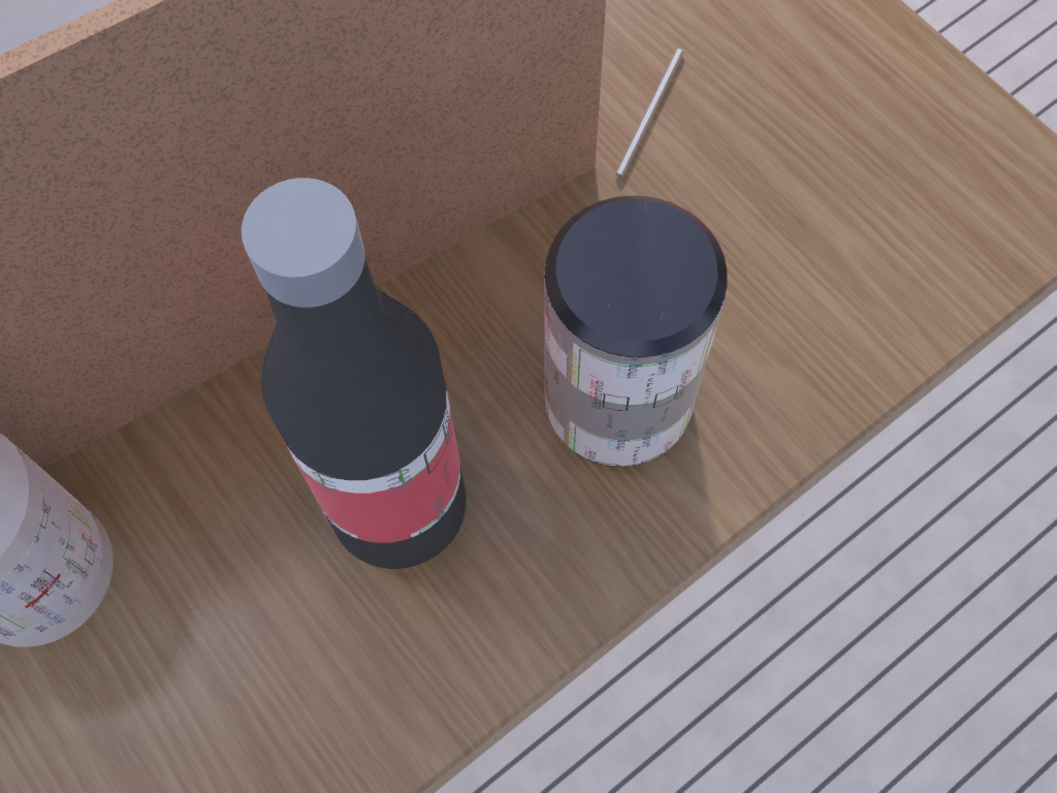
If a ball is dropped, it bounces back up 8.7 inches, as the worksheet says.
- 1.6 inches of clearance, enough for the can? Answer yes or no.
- No.
